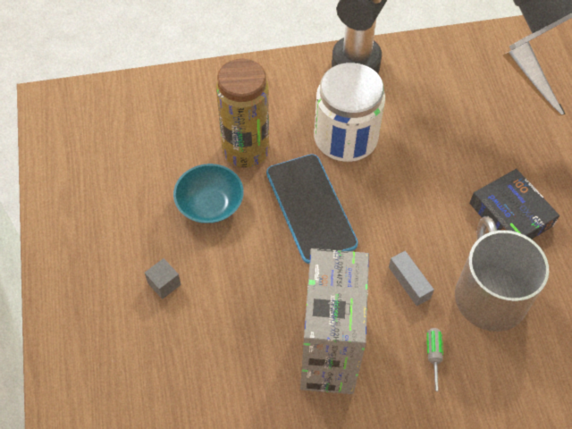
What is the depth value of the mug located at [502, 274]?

About 38.8 in.

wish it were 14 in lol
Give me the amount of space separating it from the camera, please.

That's 38.8 in.

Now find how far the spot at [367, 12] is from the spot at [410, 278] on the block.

Somewhere around 13.4 in.

